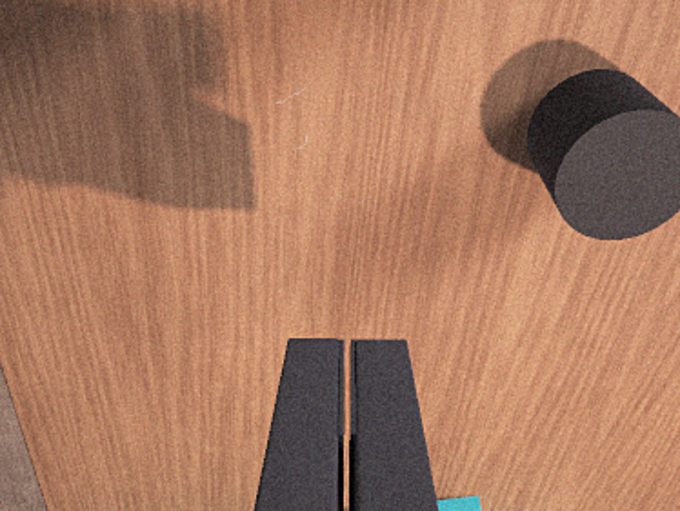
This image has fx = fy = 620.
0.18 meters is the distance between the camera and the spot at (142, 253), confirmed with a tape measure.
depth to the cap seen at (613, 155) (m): 0.13
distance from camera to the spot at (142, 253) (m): 0.18
